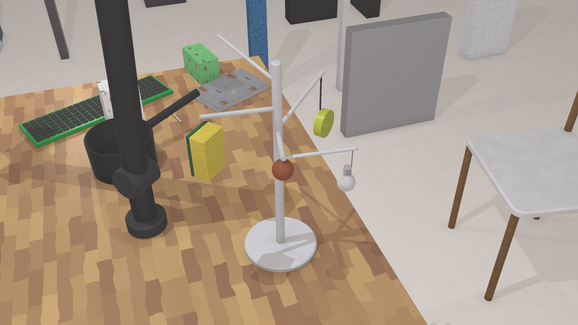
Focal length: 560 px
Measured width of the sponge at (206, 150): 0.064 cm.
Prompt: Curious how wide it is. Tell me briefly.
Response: That 0.064 cm doesn't fit this picture. I'd estimate 0.064 meters.

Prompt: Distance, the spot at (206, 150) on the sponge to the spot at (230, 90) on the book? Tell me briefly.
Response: ~0.826 meters

